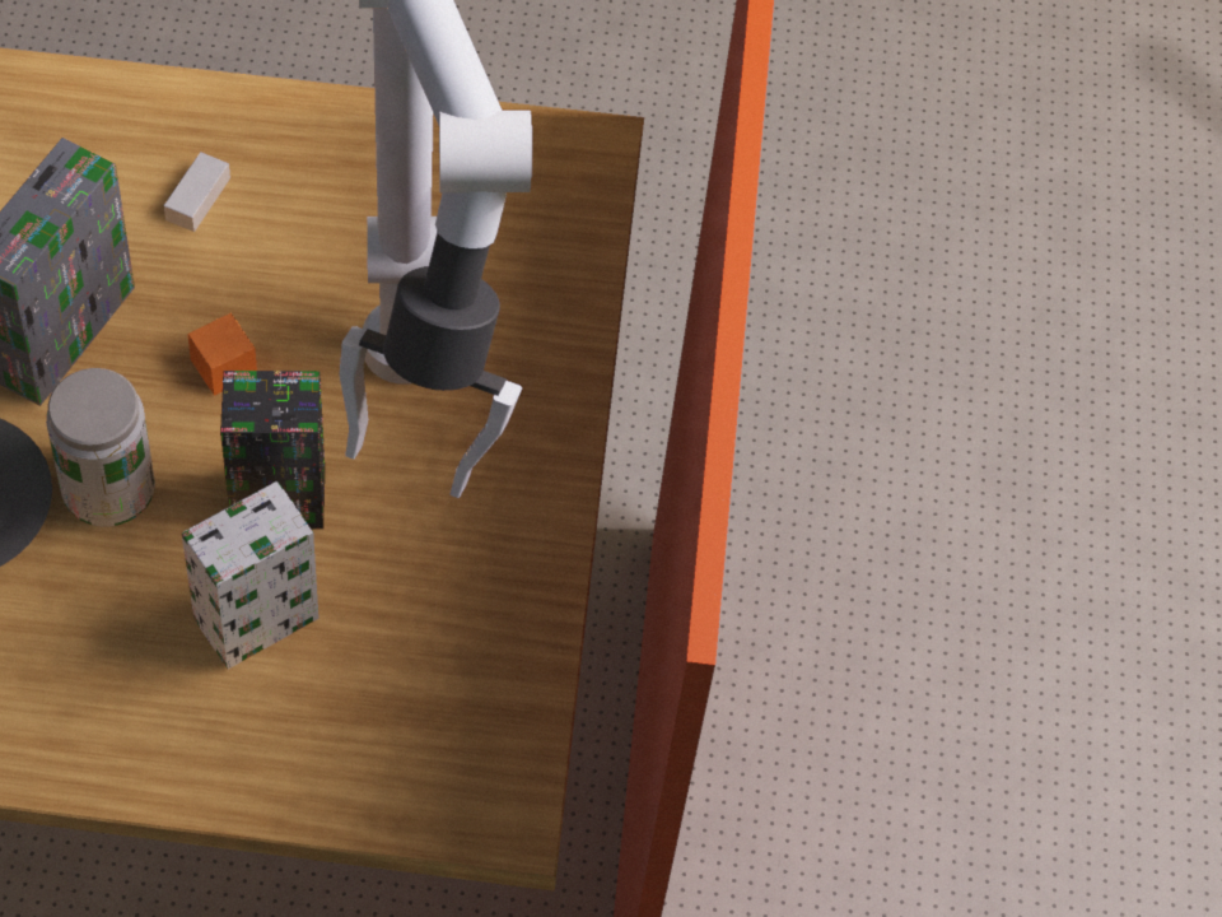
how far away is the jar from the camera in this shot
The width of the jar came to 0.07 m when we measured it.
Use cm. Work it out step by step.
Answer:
Actual size = 7.0 cm, as given
Edges: (54, 456), (146, 438)
Size in the image = √((146 - 54)² + (456 - 438)²) = 94 px
Focal length ≈ 2700 px
Distance from the camera = focal length · actual size / size in the image = 2700 · 7.0 / 94 = 201.1 cm
